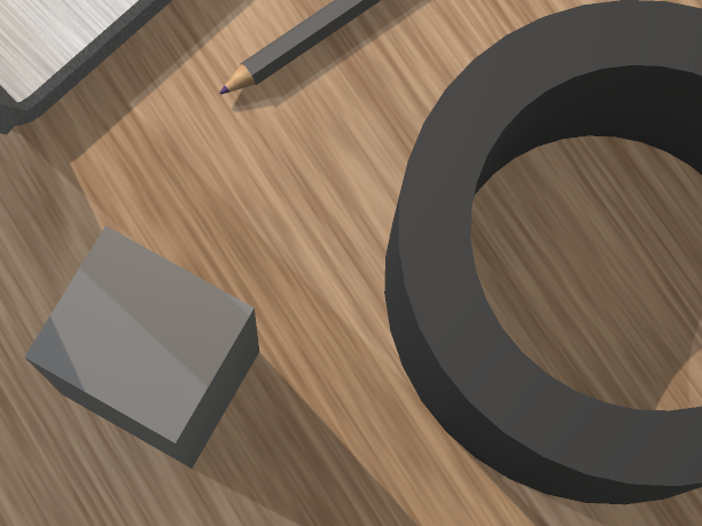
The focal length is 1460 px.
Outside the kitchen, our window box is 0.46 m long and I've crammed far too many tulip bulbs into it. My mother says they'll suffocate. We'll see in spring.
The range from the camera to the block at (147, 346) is 0.3 m.
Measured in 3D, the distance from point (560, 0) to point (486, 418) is 0.13 m.
